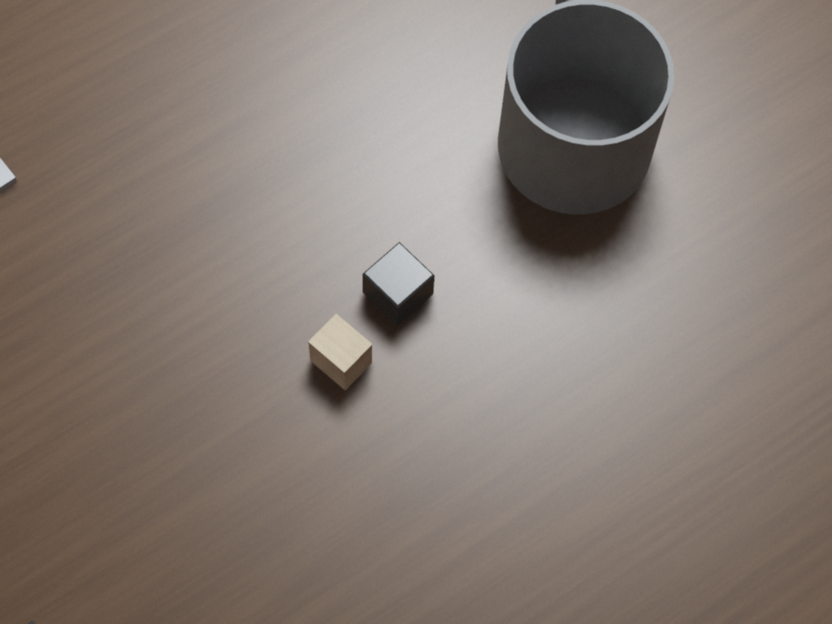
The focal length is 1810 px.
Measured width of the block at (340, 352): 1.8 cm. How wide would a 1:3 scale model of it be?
That comes to 0.6 cm.
